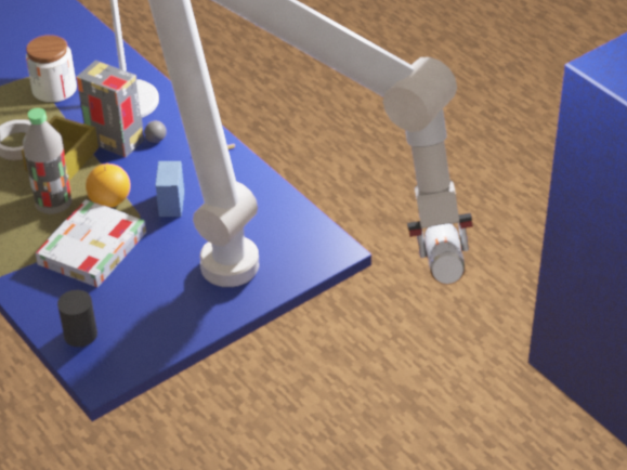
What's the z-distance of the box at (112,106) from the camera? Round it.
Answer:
2.7 metres
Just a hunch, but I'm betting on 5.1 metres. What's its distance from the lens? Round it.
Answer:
2.7 metres
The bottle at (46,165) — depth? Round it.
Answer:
2.6 metres
